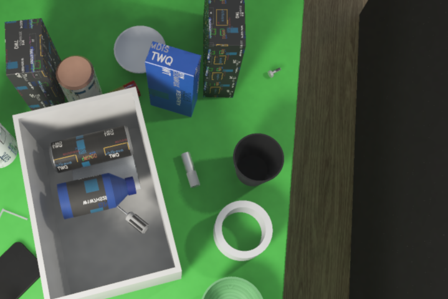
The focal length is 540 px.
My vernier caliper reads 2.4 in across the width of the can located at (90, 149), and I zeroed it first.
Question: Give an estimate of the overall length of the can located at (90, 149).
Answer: 6.3 in

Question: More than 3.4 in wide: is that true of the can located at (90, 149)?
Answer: No

